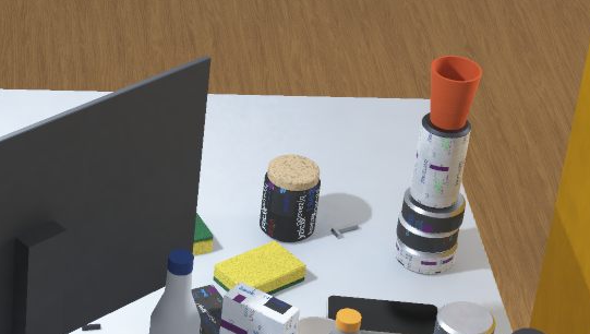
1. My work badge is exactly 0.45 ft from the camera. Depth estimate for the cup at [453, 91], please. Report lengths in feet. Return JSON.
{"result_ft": 8.5}
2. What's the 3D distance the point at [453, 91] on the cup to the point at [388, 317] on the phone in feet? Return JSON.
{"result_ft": 1}
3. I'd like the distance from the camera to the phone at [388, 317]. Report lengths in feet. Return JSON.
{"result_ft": 8.7}
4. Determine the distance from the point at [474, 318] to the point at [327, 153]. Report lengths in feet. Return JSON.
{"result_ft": 1.8}
